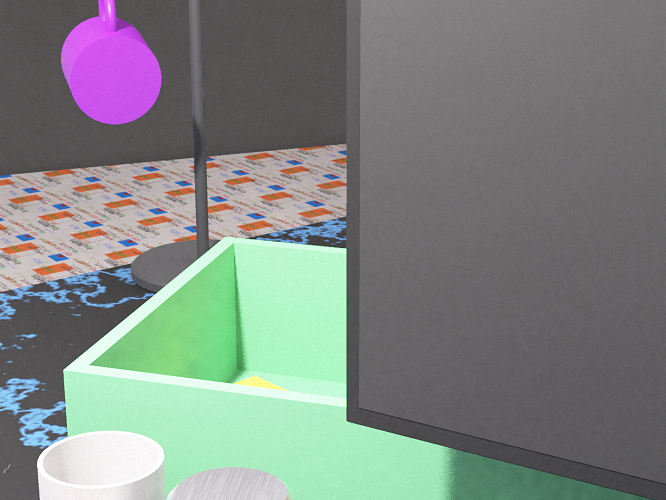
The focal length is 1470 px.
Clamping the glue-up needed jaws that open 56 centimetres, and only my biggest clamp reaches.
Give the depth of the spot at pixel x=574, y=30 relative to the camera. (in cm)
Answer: 73
